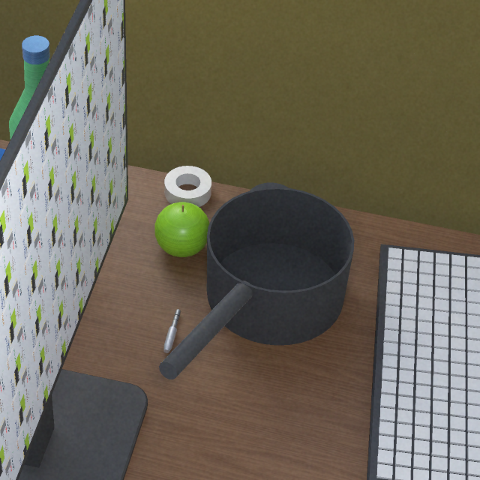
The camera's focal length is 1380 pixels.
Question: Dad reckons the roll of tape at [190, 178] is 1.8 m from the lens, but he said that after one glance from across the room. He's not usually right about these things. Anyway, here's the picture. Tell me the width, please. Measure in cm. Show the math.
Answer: Distance: about 177.1 cm
Edges: (164, 183), (211, 188)
Apparent size = sqrt((211 - 164)^2 + (188 - 183)^2) = 47 px
Physical size = distance * apparent size / focal length = 177.1 * 47 / 1380 = 6.0 cm
